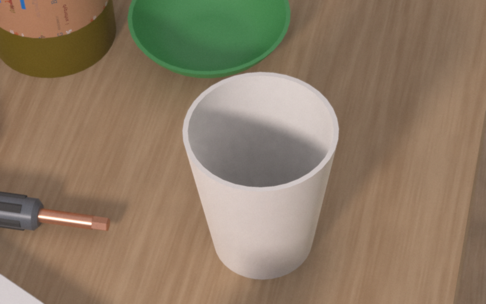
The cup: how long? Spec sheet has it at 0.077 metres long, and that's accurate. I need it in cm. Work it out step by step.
True size ~ 7.7 cm, as given
No estimate is needed, so the answer is 7.7 cm.
